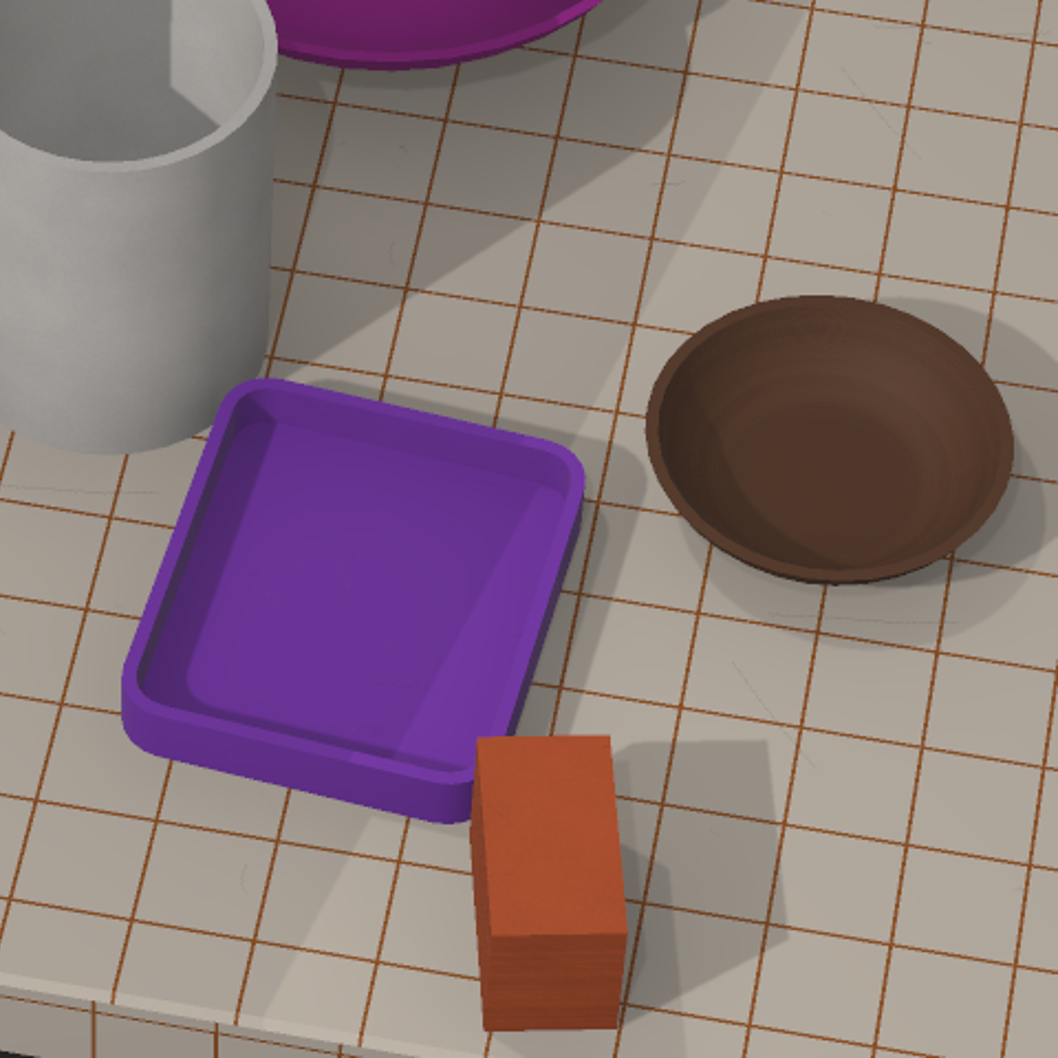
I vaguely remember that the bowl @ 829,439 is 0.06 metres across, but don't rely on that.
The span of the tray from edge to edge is 0.09 metres.
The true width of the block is 0.03 metres.
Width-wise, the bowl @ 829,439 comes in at 0.08 metres.
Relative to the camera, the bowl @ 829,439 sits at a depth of 1.49 metres.
